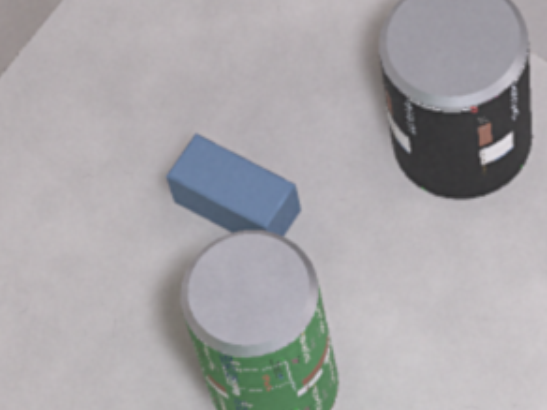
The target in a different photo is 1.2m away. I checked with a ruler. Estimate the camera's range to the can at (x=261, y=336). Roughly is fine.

1.3m.

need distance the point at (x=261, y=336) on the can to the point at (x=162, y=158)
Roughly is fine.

0.2m.

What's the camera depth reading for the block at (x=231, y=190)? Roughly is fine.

1.4m.

